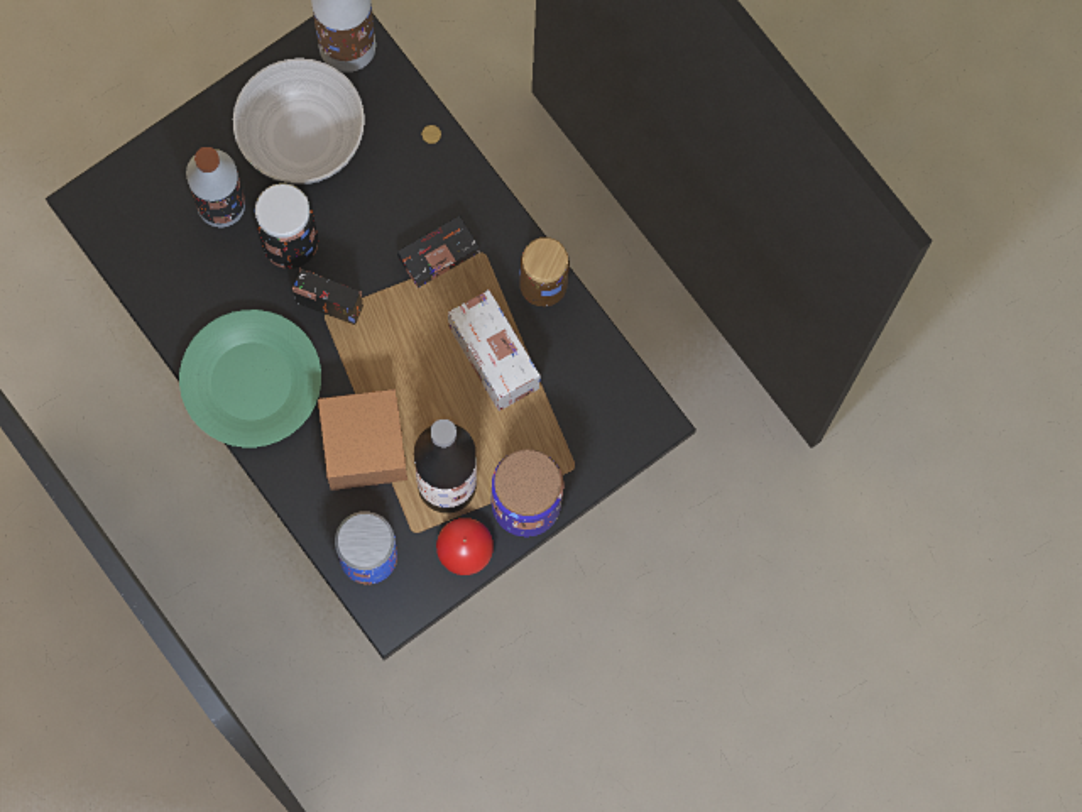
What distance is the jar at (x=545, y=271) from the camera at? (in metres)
3.34 meters.

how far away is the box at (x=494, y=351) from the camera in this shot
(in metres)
3.36 meters.

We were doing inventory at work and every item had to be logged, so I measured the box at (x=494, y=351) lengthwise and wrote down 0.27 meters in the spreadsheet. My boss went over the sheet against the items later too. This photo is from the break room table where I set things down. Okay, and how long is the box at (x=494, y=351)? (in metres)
0.27 meters.

